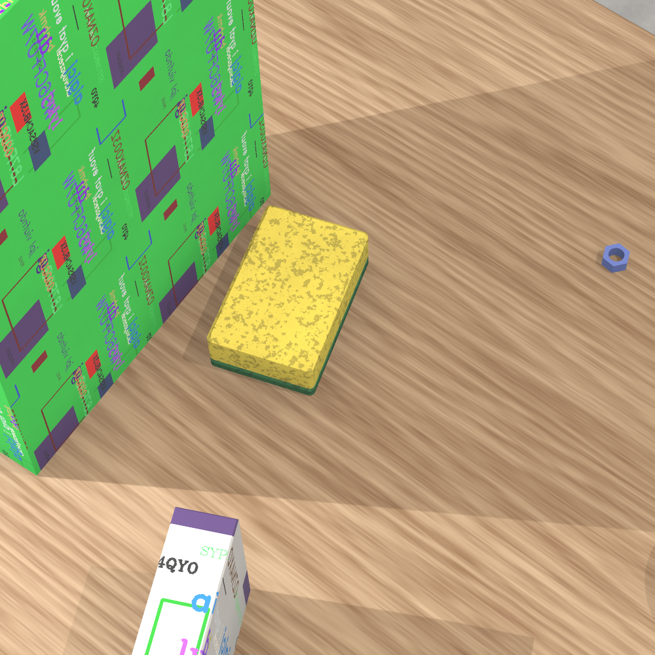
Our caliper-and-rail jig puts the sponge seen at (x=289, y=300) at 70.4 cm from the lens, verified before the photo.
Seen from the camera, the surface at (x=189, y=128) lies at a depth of 65.4 cm.
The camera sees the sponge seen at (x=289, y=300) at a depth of 70.4 cm.
